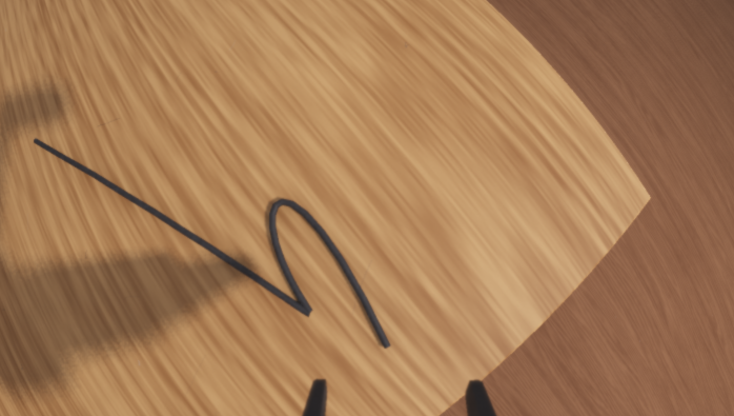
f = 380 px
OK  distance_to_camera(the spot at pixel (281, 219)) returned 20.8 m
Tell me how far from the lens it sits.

That 20.8 m doesn't fit this picture. I'd estimate 20.8 centimetres.

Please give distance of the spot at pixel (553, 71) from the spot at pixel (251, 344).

26.1 centimetres

